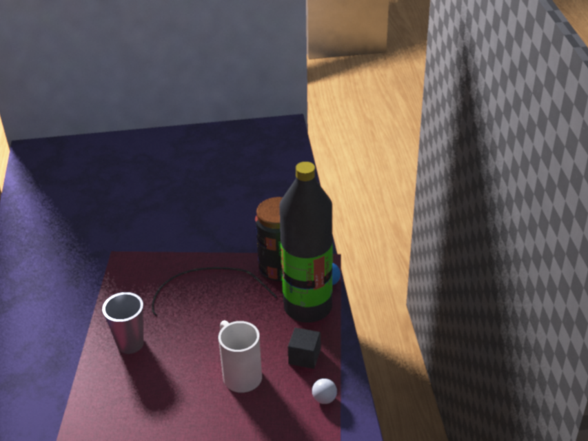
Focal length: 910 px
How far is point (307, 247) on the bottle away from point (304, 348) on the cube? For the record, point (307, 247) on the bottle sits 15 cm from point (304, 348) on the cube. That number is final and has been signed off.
You said it's 15 cm.
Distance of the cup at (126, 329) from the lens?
The camera is 136 cm from the cup at (126, 329).
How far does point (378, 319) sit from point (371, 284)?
Straight line: 12 cm.
